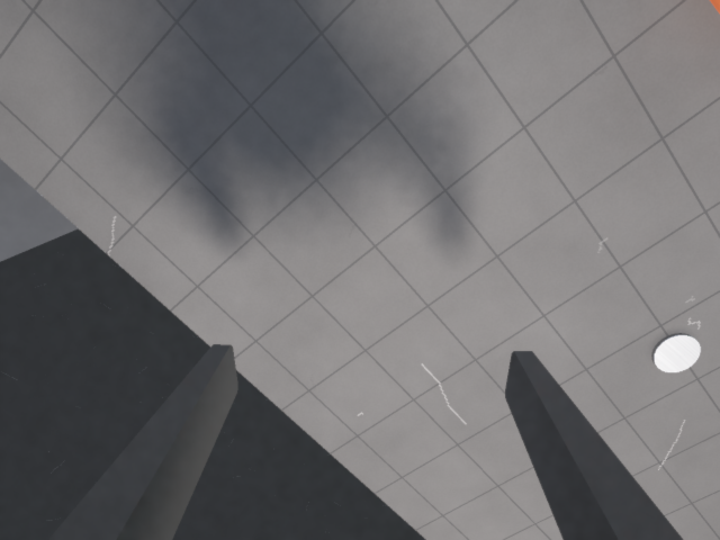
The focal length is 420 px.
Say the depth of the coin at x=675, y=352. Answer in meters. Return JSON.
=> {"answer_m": 0.186}
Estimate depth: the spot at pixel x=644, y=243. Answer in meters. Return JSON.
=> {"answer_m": 0.17}
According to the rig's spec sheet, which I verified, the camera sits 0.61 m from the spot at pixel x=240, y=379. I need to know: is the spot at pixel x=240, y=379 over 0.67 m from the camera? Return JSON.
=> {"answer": false}
